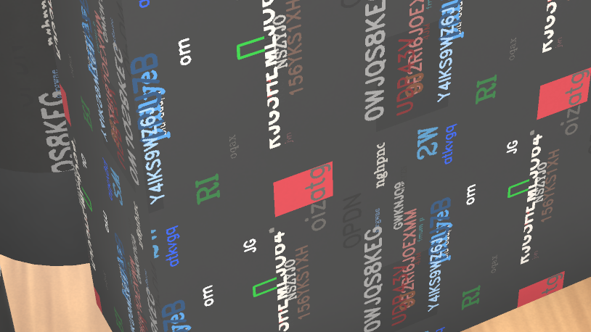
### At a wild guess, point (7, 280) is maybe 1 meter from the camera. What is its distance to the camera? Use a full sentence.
The camera sees point (7, 280) at a depth of 0.472 meters.

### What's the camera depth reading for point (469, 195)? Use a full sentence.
Point (469, 195) has a depth from the camera of 0.412 meters.

